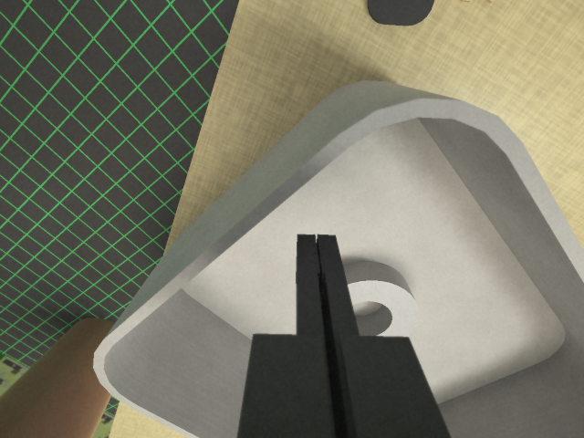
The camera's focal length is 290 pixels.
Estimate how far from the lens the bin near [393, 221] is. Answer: Approx. 17.3 cm
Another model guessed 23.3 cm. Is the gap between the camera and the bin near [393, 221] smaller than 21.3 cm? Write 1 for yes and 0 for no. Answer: 1
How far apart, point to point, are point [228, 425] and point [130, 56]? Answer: Approx. 20.4 cm
